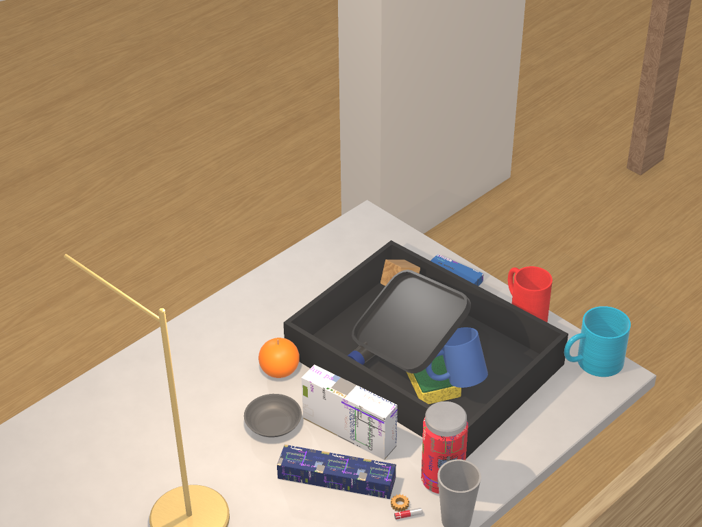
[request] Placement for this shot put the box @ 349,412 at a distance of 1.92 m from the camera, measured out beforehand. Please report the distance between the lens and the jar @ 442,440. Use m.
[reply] 1.81 m
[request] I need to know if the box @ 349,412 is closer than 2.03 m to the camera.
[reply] yes
